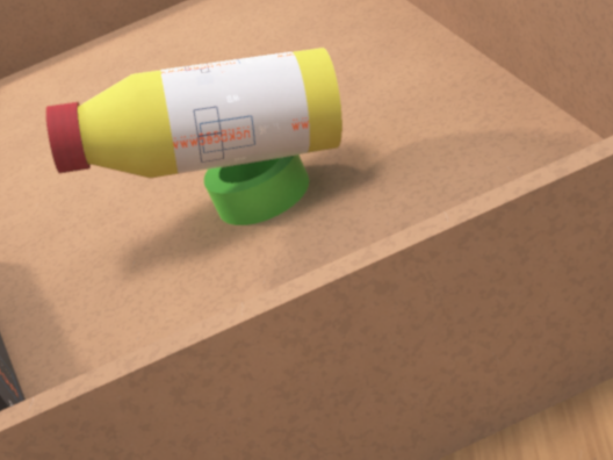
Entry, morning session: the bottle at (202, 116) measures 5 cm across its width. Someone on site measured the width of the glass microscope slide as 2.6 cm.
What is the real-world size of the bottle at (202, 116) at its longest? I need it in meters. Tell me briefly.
0.135m.
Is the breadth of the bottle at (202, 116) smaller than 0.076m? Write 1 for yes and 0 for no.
1
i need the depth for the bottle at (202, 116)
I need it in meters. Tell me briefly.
Depth: 0.369m.
